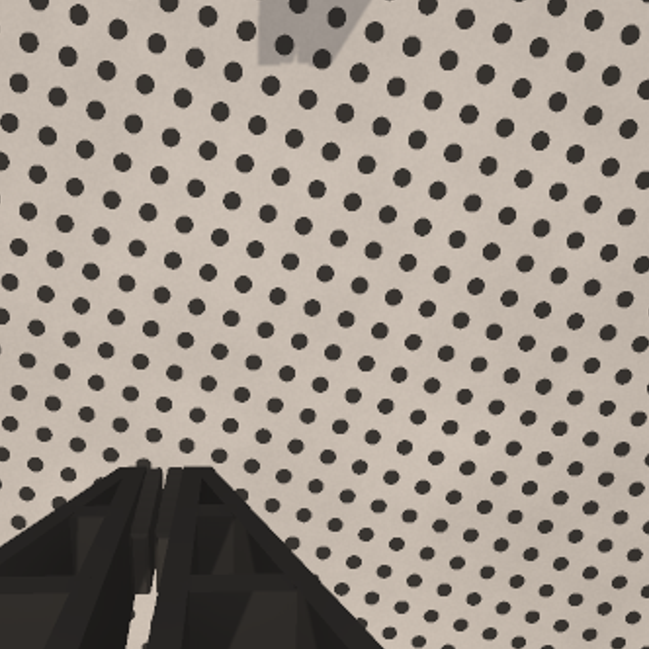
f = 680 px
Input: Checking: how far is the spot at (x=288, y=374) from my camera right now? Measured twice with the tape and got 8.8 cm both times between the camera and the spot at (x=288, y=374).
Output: 8.8 cm
